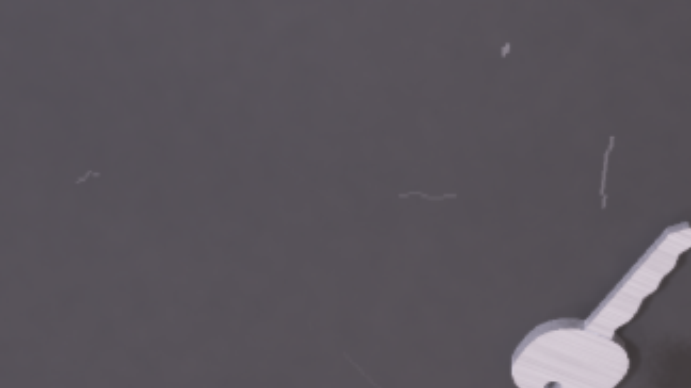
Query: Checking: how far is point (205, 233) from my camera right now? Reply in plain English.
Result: About 0.165 m from the camera.
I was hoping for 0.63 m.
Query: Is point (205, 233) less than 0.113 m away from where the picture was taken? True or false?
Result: False
